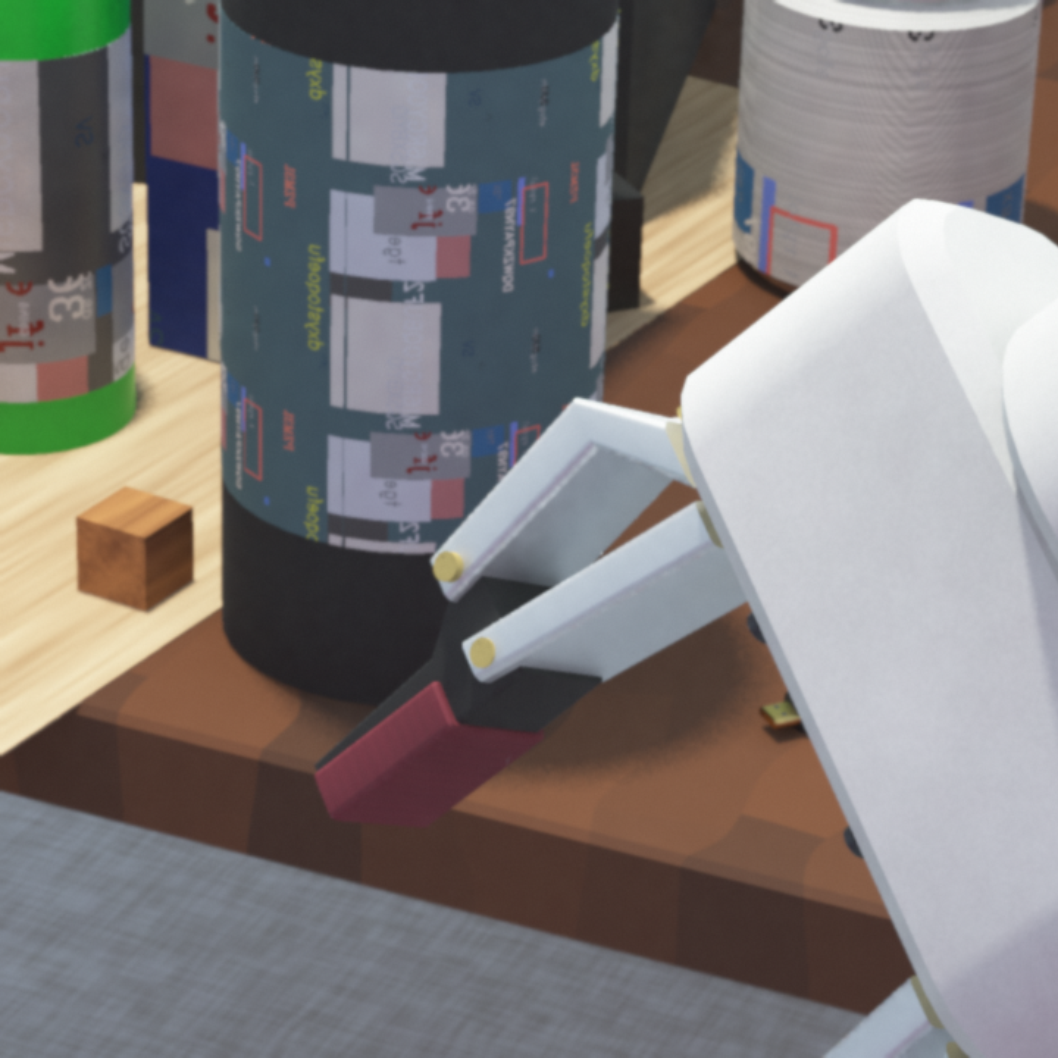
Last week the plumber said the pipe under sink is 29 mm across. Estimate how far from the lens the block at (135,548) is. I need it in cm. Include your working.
Physical size ~ 2.7 cm
Edge pixels: (77, 548), (193, 548)
Apparent size = 193 - 77 = 116 px
Focal length ~ 4130 px
Depth = focal length * physical size / apparent size = 4130 * 2.7 / 116 = 96.1 cm
